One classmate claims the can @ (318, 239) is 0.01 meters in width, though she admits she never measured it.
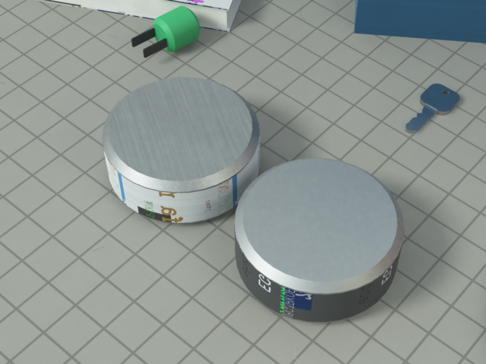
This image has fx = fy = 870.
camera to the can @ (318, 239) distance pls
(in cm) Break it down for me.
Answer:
True size ~ 8.2 cm
Opposite edges: (234, 237), (402, 243)
Size in the image = sqrt((402 - 234)**2 + (243 - 237)**2) = 168 px
Depth = focal length * true size / size in the image = 870 * 8.2 / 168 = 42.5 cm
